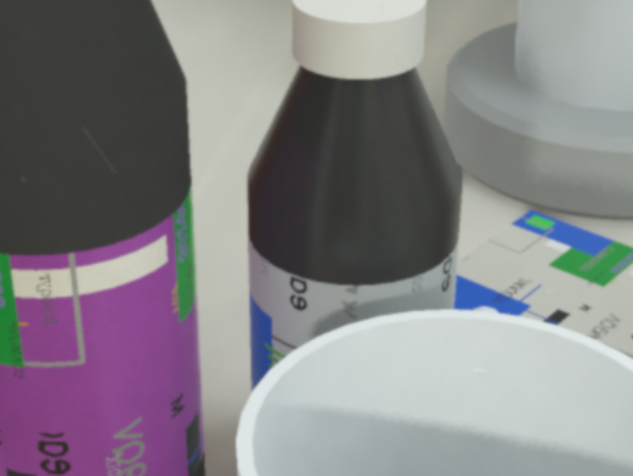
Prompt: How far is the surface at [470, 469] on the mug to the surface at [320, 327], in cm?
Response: 4.9 cm

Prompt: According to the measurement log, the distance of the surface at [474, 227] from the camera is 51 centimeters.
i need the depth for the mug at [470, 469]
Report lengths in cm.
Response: 31.3 cm

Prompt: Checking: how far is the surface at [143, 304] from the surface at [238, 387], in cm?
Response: 14.3 cm

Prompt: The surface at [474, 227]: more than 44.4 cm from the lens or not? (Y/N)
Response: Y

